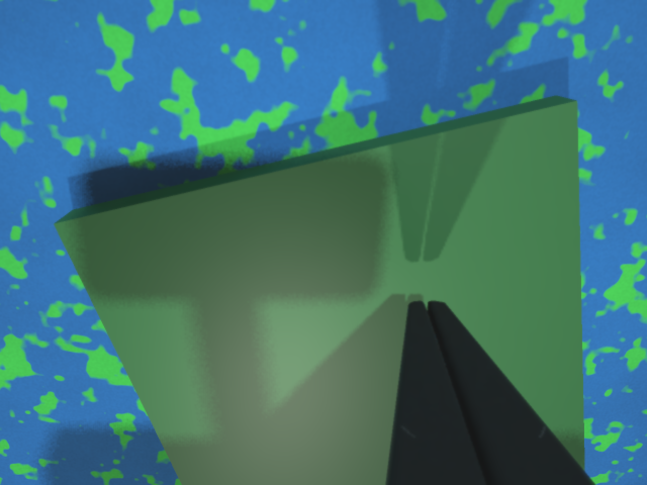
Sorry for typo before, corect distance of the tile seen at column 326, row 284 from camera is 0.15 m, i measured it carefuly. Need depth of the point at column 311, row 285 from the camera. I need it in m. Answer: 0.15 m
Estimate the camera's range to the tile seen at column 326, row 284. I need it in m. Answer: 0.15 m
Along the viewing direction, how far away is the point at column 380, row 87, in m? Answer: 0.139 m
